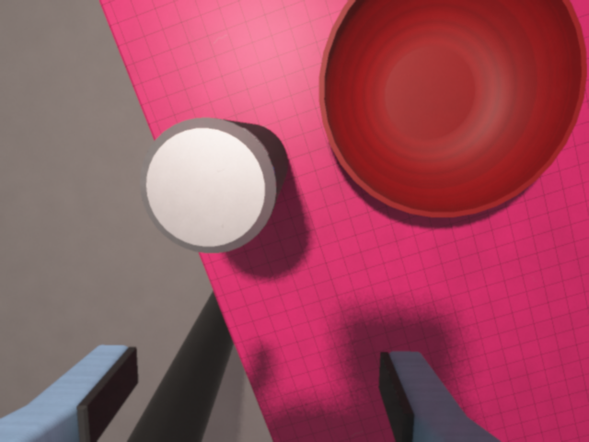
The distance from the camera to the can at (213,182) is 15.9 cm.
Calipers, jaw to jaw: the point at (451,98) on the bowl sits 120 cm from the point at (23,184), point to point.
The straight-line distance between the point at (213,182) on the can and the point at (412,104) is 17.6 cm.
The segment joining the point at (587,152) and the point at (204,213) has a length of 27.3 cm.
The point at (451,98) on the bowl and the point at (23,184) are 120 cm apart.
